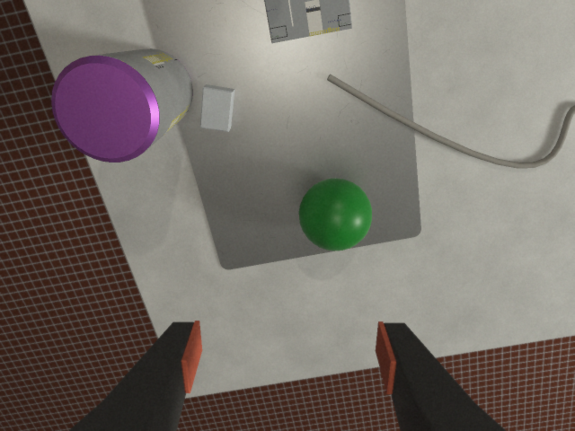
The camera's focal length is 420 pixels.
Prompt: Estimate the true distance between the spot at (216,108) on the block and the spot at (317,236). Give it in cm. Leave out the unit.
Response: 14

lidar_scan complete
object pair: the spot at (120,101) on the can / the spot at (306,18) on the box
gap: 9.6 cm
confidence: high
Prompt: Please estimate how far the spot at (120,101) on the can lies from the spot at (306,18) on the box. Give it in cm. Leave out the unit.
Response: 9.6

